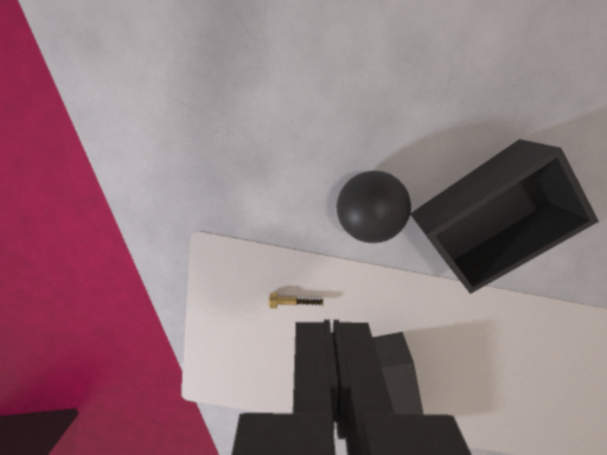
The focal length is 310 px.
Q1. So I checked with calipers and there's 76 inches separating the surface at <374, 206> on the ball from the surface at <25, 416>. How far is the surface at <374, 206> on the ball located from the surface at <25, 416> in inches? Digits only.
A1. 76

